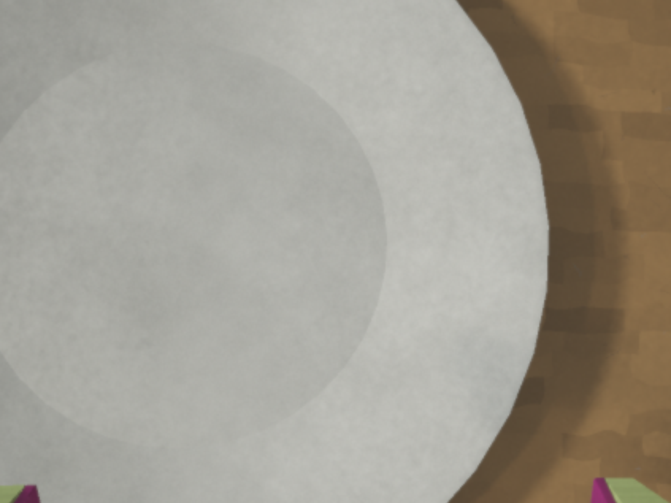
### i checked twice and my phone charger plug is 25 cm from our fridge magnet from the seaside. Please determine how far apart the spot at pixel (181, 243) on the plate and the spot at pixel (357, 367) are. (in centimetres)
8 cm

